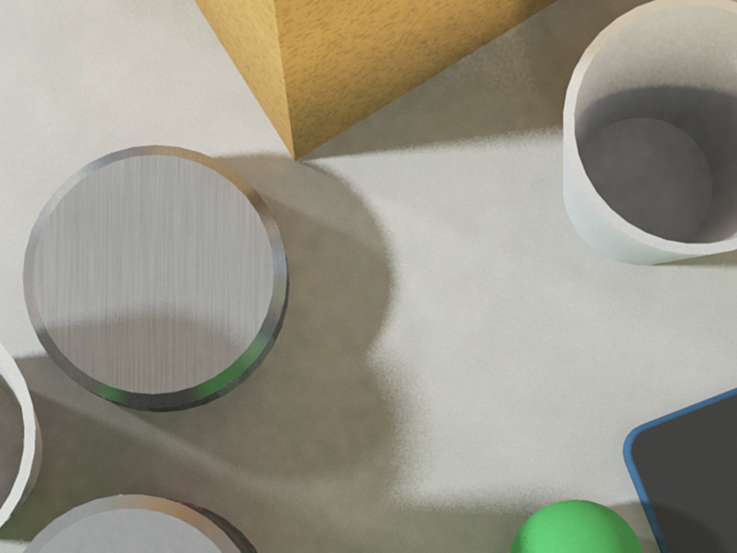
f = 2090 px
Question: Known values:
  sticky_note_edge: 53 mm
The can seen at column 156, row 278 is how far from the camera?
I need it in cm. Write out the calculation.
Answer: Real size ~ 8.6 cm
Edges: (62, 183), (251, 372)
Size in pixels = sqrt((251 - 62)**2 + (372 - 183)**2) = 267 px
Depth = focal length * real size / size in pixels = 2090 * 8.6 / 267 = 67.3 cm
